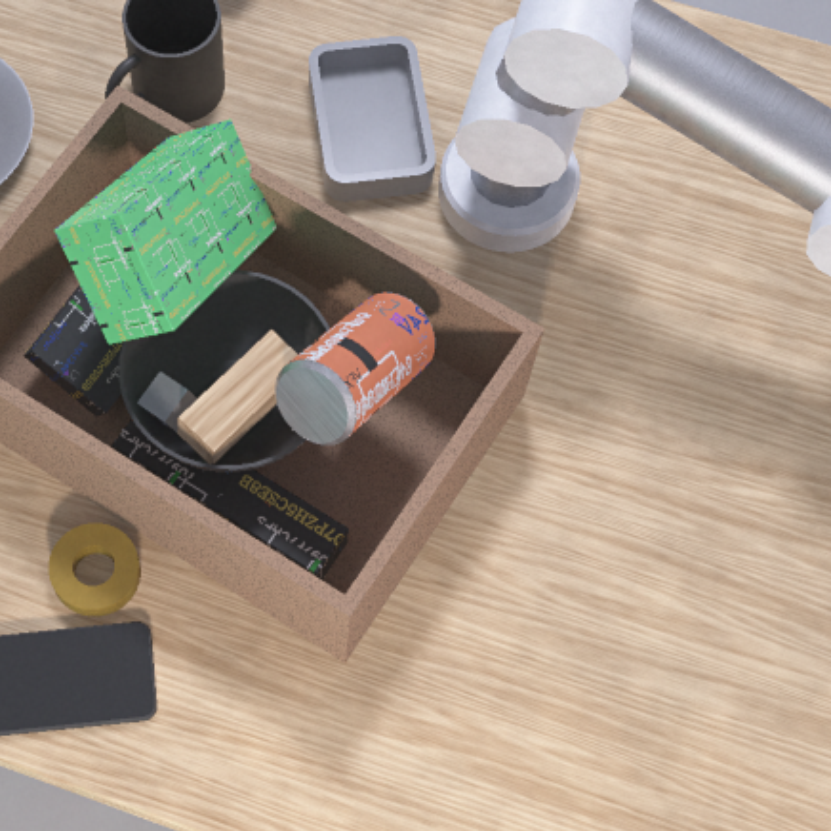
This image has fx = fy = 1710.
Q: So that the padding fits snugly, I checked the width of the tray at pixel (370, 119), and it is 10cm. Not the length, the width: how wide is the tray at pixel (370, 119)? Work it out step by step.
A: Actual span: about 10.0 cm (from the question)
There's nothing to calculate: the width is 10.0 cm.
